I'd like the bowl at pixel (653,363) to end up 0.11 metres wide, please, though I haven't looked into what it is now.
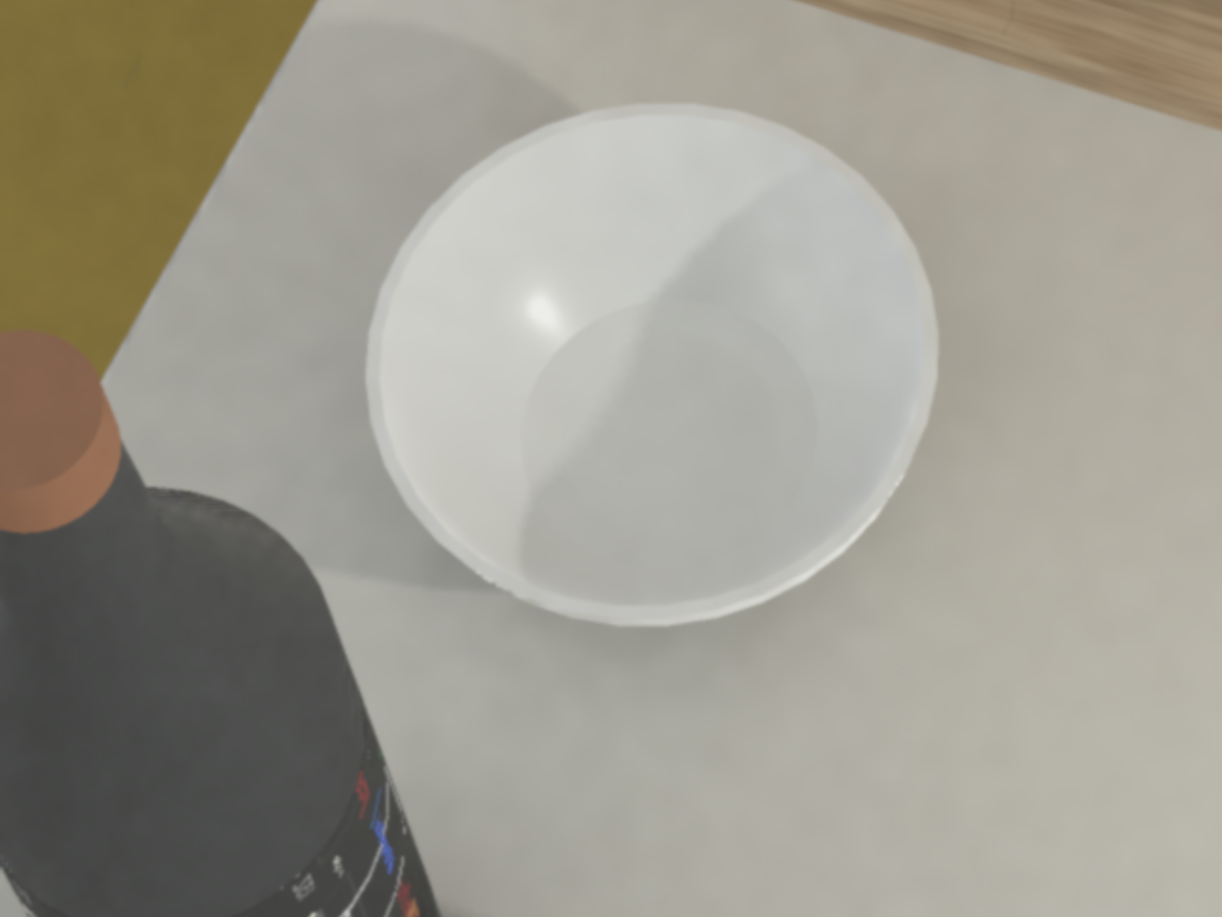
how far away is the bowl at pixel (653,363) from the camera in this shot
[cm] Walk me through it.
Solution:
Physical span ≈ 12.4 cm
Edges: (366, 364), (936, 364)
Span in pixels = 936 - 366 = 570 px
Focal length ≈ 5790 px
Distance from the camera = focal length × physical span / span in pixels = 5790 × 12.4 / 570 = 126.0 cm
